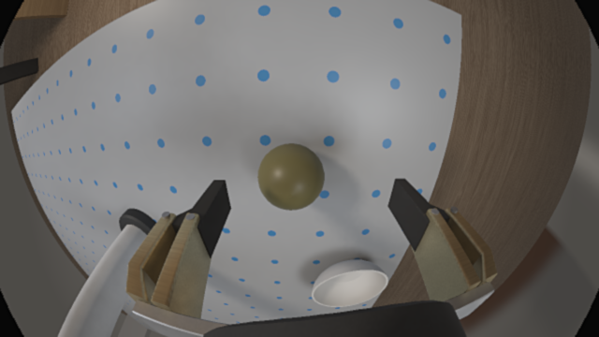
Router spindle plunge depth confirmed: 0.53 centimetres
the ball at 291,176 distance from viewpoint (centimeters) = 14
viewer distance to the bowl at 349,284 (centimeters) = 29
